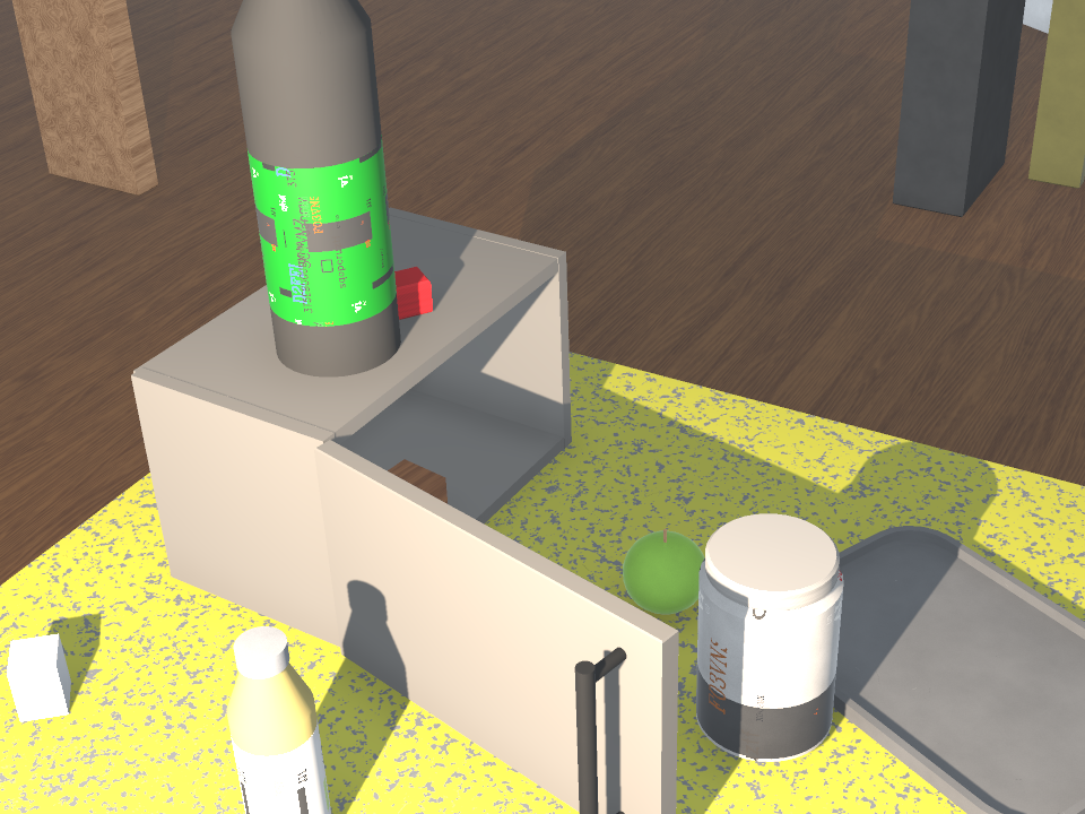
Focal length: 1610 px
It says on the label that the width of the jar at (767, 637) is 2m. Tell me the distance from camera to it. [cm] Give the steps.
2m can't be right, so I'll go by the picture.
Physical size ≈ 8.6 cm
Endpoints: (698, 631), (837, 643)
Apparent size = sqrt((837 - 698)^2 + (643 - 631)^2) = 140 px
Depth = focal length * physical size / apparent size = 1610 * 8.6 / 140 = 98.9 cm
